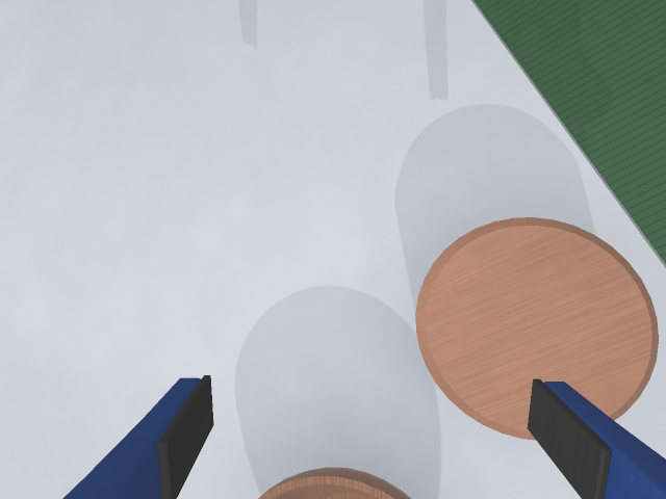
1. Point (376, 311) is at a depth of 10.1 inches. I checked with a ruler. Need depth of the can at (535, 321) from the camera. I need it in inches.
7.4 inches.
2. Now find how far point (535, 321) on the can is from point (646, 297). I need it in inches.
2.1 inches
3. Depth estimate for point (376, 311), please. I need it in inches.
The depth is 10.1 inches.
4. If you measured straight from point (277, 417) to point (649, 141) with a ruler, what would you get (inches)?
I get 65.4 inches.
